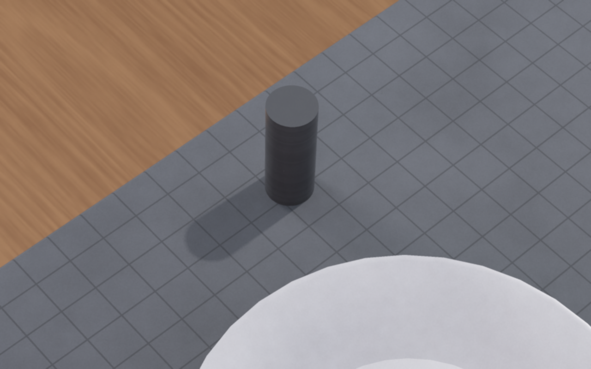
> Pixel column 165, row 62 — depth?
Approximately 1583 mm.
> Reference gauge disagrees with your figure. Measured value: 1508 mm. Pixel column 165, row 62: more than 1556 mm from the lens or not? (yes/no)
No.
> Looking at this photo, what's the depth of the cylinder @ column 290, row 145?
Approximately 659 mm.
